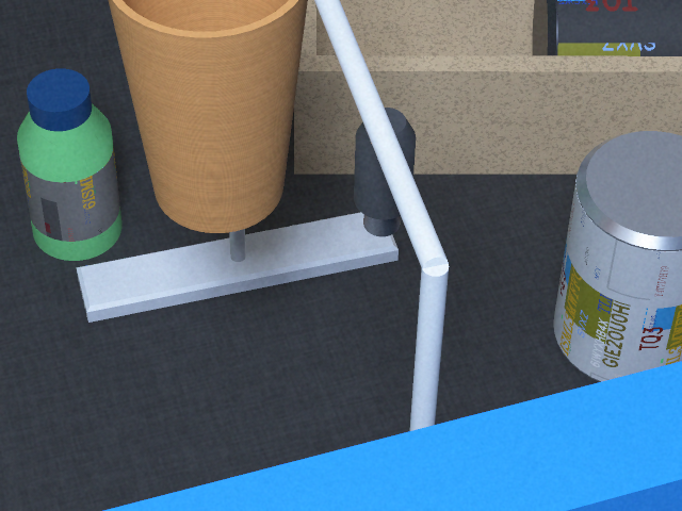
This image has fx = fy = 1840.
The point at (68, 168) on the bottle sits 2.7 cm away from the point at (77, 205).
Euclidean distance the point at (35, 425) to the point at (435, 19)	35 cm.
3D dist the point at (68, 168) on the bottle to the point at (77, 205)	2.7 cm.
